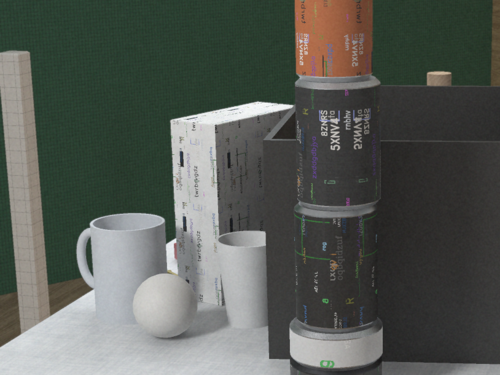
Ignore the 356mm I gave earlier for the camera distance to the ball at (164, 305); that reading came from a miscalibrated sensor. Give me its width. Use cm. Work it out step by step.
Distance from the camera ≈ 129.8 cm
Edge pixels: (142, 328), (187, 283)
Apparent size = √((187 − 142)² + (328 − 283)²) = 64 px
Focal length ≈ 1260 px
True size = distance from the camera × apparent size / focal length = 129.8 × 64 / 1260 = 6.6 cm
